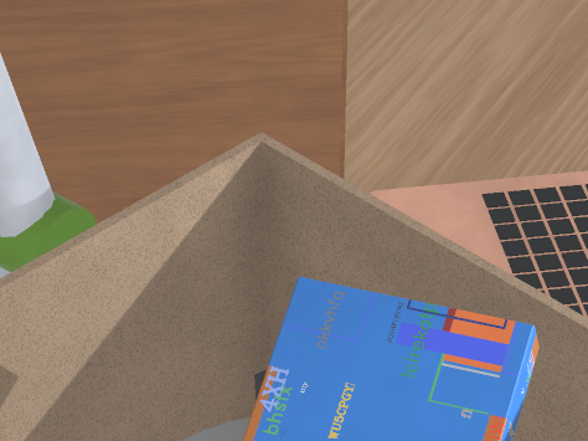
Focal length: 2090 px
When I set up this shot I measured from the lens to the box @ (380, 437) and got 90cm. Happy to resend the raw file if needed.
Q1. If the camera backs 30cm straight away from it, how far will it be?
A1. 120cm

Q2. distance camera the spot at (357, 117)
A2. 142.6cm

